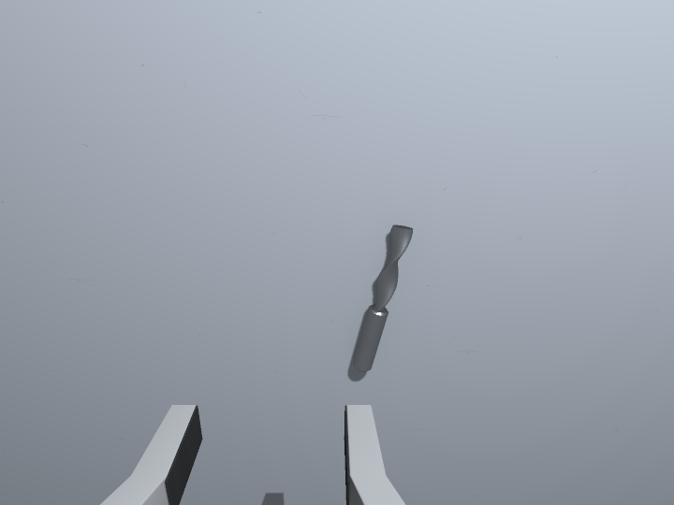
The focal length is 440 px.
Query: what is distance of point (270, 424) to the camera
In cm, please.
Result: Approx. 27.9cm
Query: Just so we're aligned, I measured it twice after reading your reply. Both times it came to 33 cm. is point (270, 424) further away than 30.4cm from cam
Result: Yep
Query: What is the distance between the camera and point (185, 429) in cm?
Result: Approx. 16.9cm
